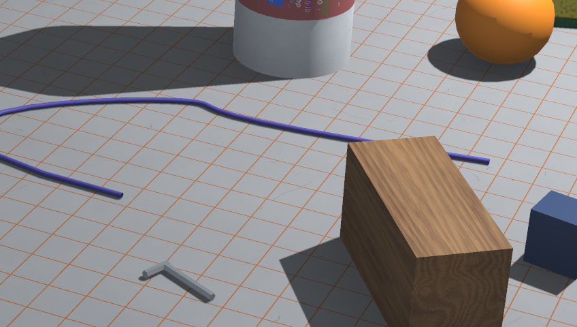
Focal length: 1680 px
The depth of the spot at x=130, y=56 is 1066 mm.
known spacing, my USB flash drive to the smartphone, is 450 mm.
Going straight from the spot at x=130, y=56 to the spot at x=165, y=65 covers 25 mm.
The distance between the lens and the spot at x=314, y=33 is 1039 mm.
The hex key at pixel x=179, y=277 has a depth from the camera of 842 mm.
